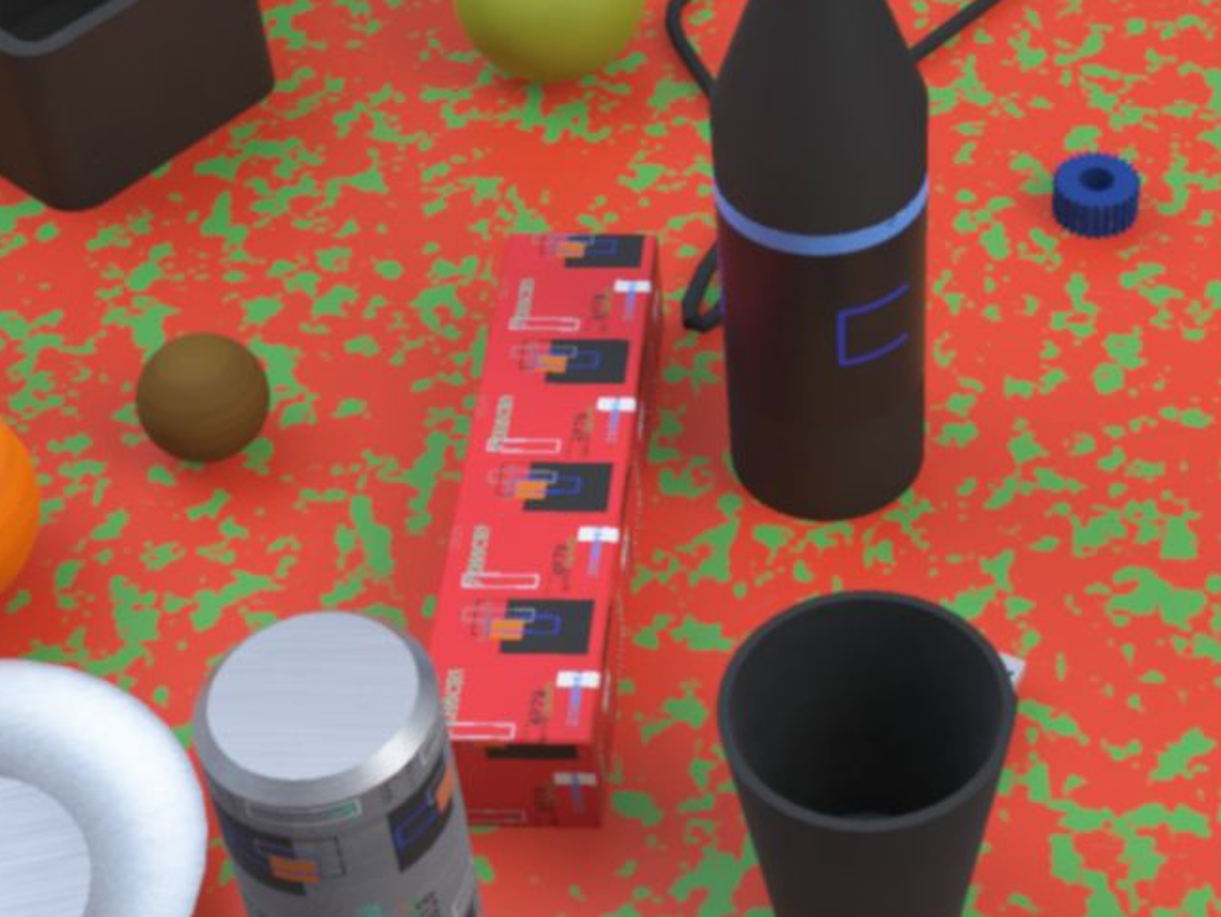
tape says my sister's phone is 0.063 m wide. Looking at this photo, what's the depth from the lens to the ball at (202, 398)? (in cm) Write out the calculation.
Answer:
True size ≈ 3.9 cm
Edge pixels: (135, 398), (269, 398)
Size in pixels = 269 - 135 = 134 px
Focal length ≈ 2530 px
Depth = focal length · true size / size in pixels = 2530 · 3.9 / 134 = 73.6 cm
